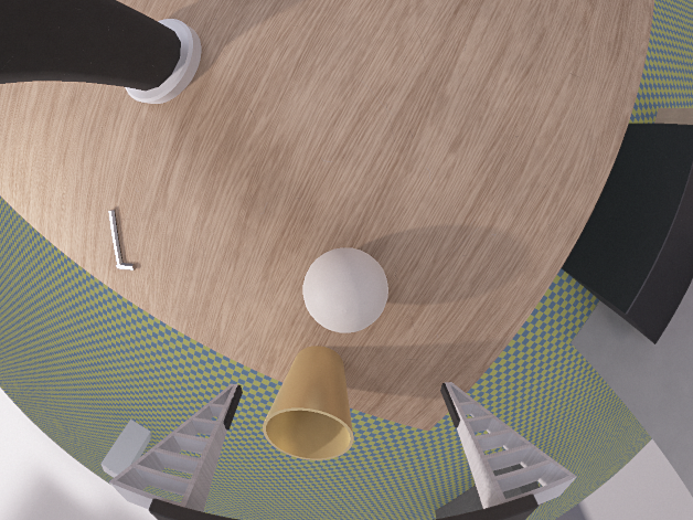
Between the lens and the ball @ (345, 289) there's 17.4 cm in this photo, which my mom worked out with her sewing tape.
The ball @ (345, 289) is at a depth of 17.4 cm.
